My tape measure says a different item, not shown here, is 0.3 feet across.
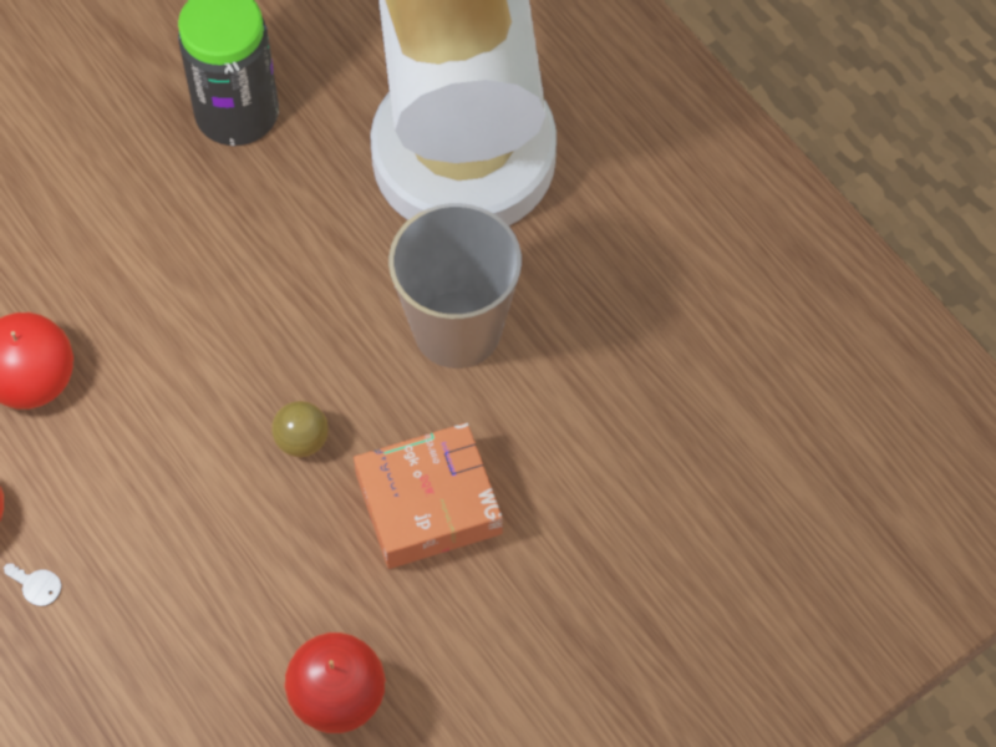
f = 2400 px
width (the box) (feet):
0.3
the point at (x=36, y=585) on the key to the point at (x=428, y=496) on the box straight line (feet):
0.9
